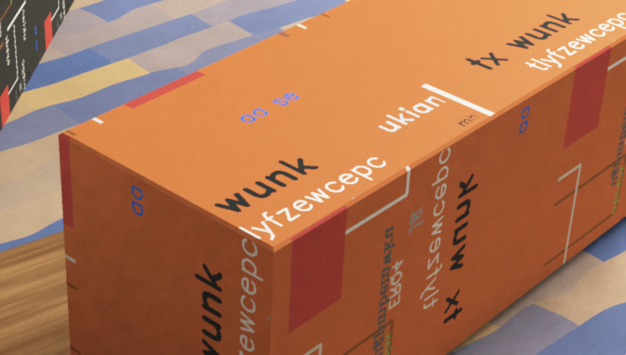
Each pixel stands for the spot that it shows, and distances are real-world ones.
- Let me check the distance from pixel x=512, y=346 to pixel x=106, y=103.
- roughly 7in
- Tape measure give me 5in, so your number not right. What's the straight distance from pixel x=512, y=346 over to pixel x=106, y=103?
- Based on your figure, 5in.
